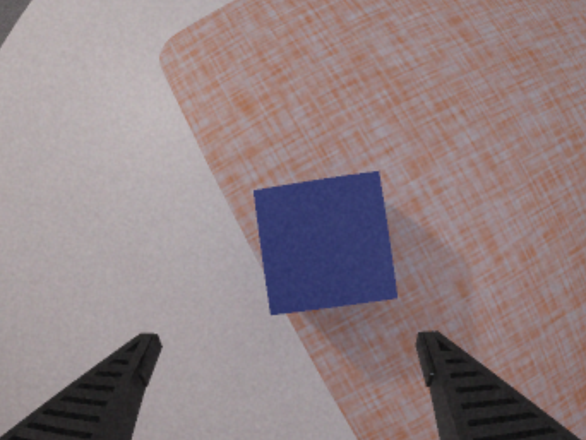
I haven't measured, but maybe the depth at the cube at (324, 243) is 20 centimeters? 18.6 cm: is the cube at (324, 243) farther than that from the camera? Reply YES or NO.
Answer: NO.
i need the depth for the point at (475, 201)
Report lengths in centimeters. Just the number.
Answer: 19.7
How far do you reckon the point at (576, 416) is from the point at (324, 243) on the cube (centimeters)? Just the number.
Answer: 19.1
